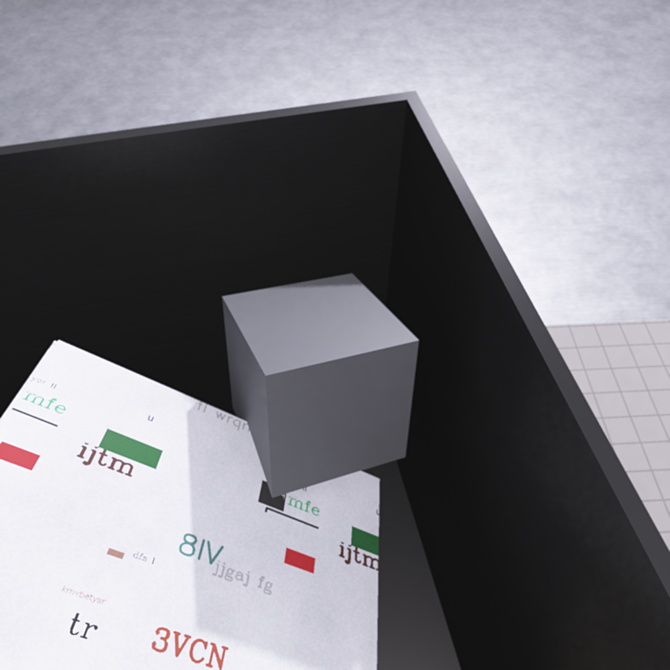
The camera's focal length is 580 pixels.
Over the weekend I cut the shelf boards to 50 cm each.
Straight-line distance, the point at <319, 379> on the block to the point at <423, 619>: 21 cm.
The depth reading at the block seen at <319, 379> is 16 cm.
